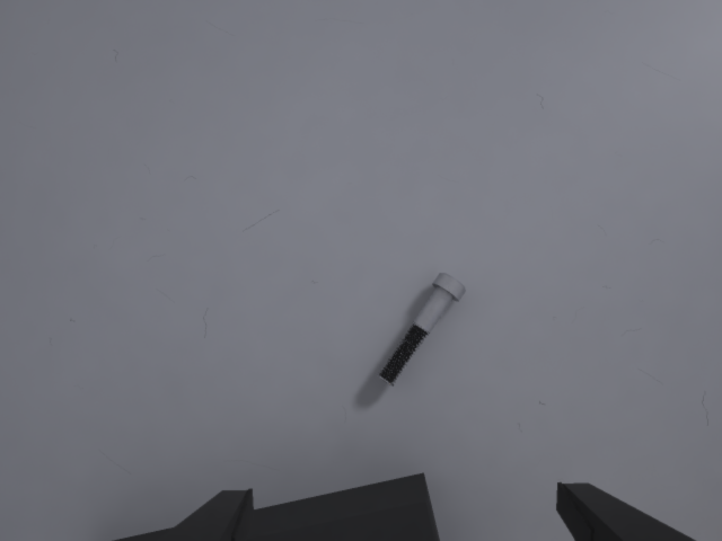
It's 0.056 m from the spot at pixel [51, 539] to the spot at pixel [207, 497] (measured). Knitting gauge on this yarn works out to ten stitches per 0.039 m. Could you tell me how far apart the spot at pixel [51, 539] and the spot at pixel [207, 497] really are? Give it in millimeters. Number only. 56
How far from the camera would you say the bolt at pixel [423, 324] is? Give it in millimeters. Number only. 167
